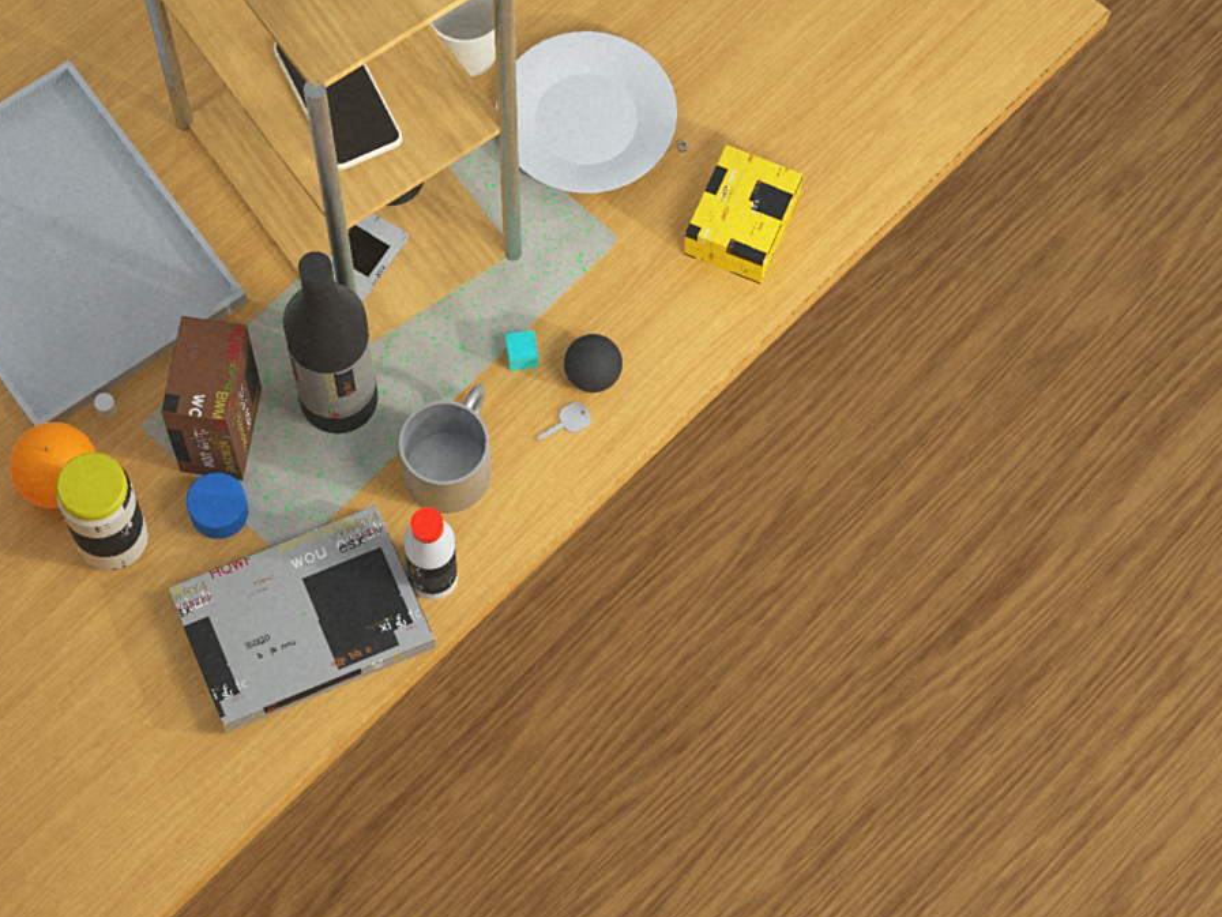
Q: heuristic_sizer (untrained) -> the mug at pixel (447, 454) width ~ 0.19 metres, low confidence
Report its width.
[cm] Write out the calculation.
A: Distance from the camera ~ 293.1 cm
Endpoints: (401, 453), (489, 447)
Span in the image = sqrt((489 - 401)**2 + (453 - 447)**2) = 88 px
Focal length ~ 3060 px
Physical span = distance from the camera * span in the image / focal length = 293.1 * 88 / 3060 = 8.4 cm
